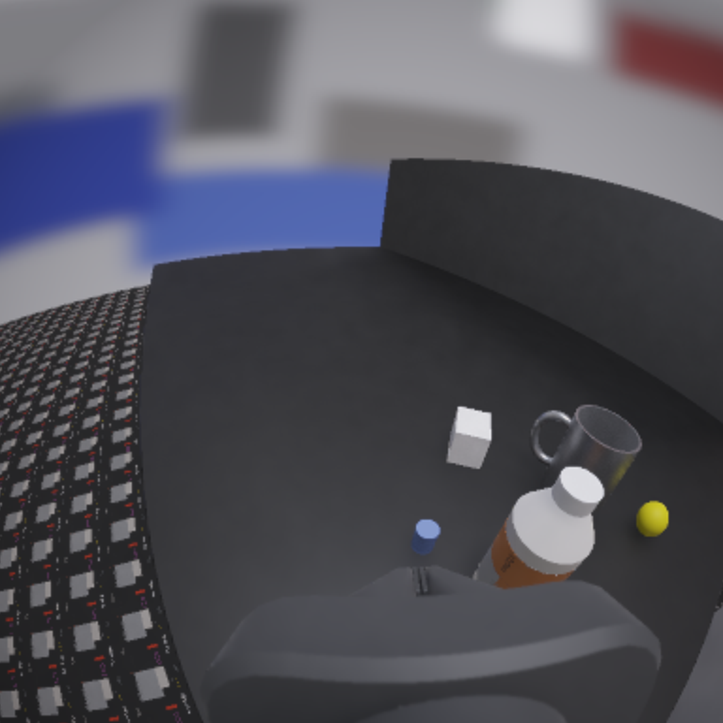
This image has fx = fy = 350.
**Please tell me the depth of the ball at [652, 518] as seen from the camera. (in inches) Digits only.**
9.6

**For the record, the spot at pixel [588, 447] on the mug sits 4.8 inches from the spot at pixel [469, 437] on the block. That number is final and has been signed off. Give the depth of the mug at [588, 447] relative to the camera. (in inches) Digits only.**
10.4

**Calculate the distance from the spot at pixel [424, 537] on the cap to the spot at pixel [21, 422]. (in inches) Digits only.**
94.3

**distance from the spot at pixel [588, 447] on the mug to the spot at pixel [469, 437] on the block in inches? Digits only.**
4.8

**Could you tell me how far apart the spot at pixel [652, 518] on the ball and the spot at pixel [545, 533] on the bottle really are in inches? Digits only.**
8.5

